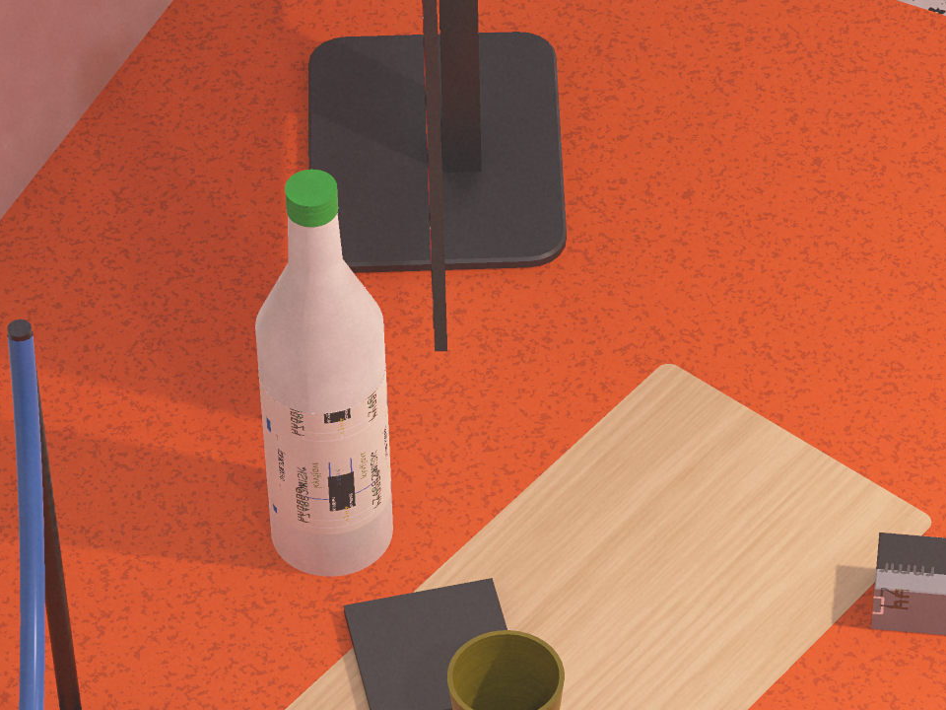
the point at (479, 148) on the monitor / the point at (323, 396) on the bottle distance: 38 cm
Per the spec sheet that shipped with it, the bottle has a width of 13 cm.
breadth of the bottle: 13 cm
